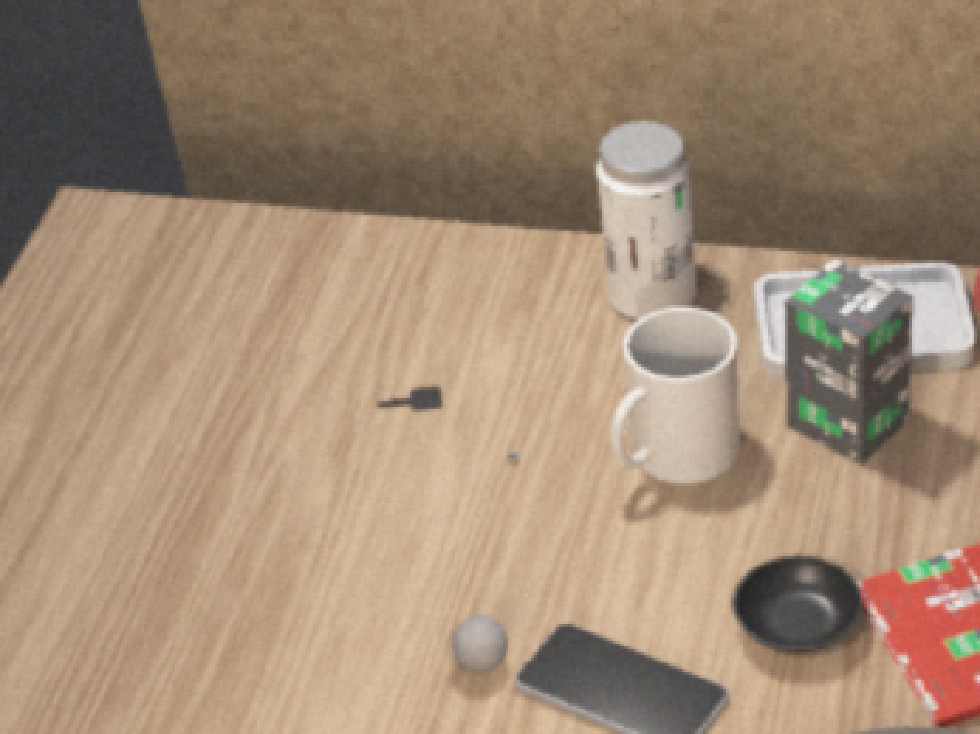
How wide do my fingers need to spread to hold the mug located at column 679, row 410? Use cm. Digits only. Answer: 8
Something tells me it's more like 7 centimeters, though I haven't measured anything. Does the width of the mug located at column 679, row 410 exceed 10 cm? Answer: no
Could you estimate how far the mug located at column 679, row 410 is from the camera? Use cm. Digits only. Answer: 171
